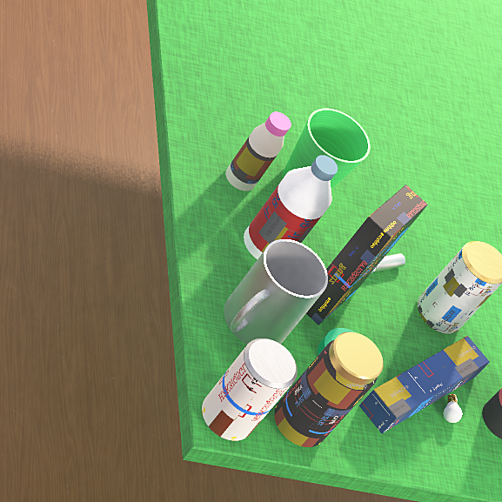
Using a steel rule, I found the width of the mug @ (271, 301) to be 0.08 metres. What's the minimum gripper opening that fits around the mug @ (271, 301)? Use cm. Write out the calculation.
Physical size = 8.0 cm (as stated)
Answer: 8.0 cm
